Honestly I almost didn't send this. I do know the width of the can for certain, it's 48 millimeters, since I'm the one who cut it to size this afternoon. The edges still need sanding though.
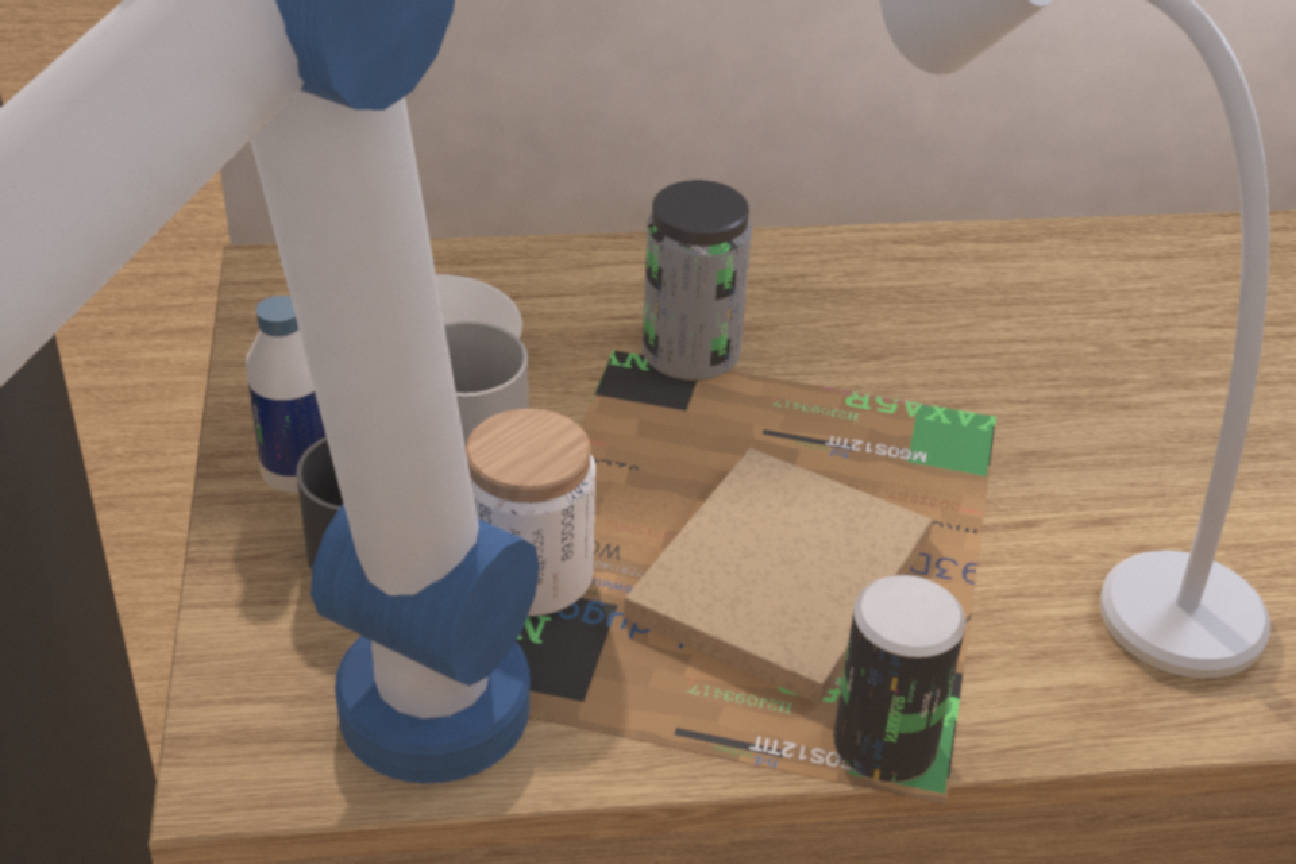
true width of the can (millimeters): 48
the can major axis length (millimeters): 100
